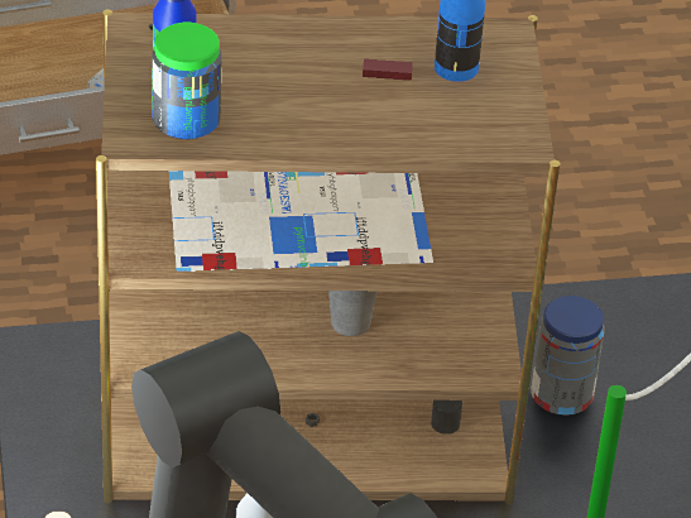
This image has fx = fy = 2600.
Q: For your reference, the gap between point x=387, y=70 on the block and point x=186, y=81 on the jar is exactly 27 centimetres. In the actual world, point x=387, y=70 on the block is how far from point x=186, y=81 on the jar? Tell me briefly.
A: Based on your figure, 27 centimetres.
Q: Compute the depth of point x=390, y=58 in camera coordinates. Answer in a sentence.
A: The camera is 301 centimetres from point x=390, y=58.
